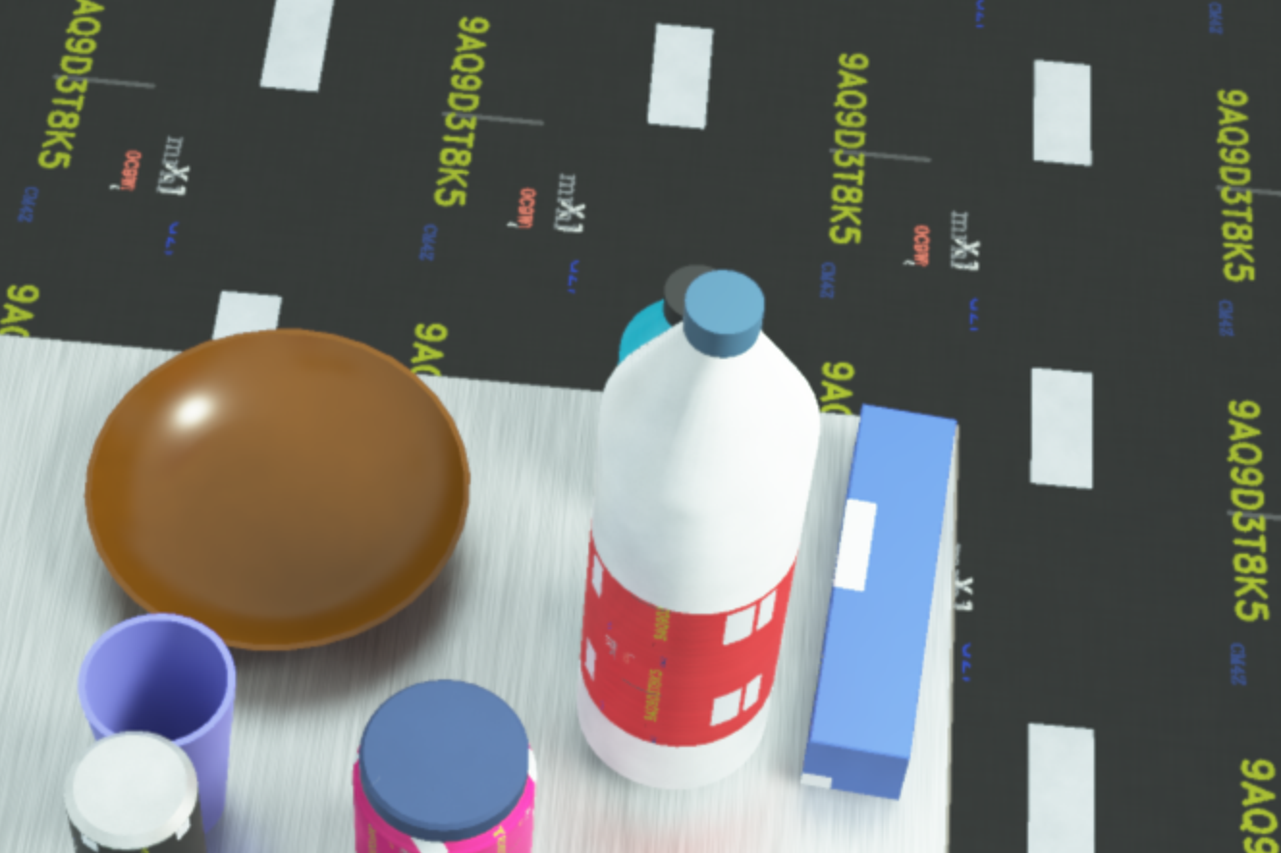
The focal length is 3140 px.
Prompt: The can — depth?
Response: 1.25 m.

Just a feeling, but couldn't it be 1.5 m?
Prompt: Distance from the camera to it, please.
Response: 1.25 m.

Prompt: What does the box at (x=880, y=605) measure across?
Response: 0.05 m.

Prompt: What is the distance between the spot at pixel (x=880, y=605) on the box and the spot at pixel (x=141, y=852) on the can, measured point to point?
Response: 0.37 m.

